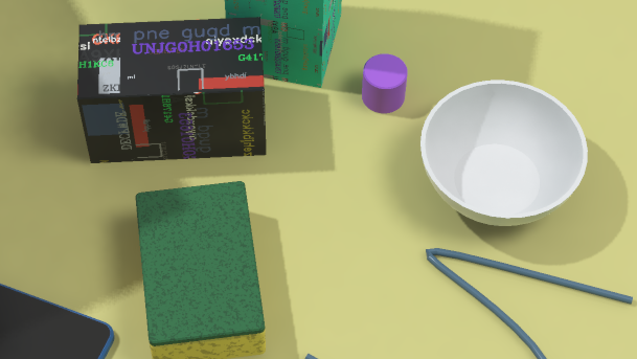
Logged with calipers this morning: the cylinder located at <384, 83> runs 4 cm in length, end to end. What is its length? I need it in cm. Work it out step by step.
Real span = 4.0 cm (your figure)
So the length is 4.0 cm.
